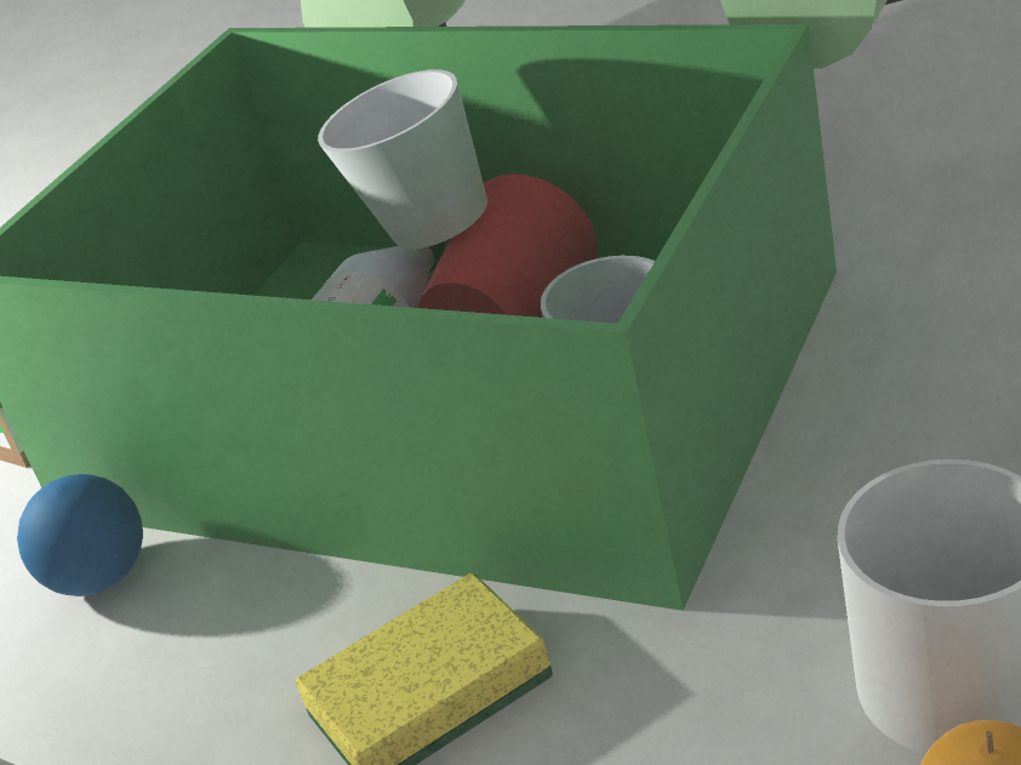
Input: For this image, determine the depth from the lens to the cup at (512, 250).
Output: The cup at (512, 250) sits about 38.3 inches away.
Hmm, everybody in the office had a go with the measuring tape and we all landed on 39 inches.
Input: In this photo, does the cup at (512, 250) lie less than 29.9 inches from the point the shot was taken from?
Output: no
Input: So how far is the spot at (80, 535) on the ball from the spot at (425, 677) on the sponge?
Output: It comes to 8.8 inches.
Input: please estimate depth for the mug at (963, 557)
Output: It's 30.2 inches away.
